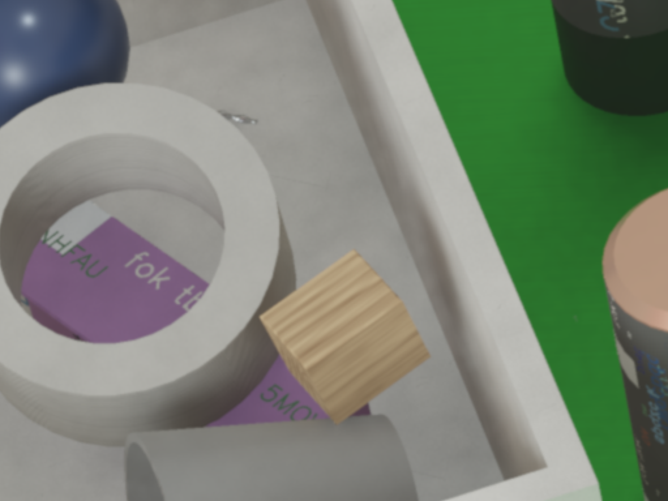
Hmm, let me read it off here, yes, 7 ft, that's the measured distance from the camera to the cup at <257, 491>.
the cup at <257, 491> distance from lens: 7 ft.
